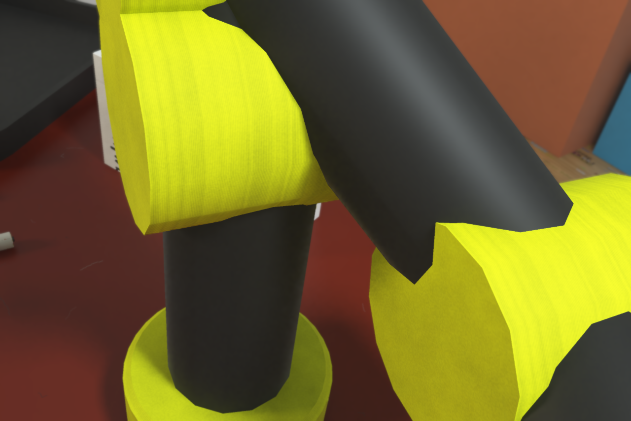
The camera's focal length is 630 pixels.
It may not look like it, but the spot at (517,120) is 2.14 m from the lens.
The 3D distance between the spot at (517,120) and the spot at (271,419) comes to 2.01 m.
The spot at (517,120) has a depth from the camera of 2.14 m.
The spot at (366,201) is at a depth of 0.2 m.
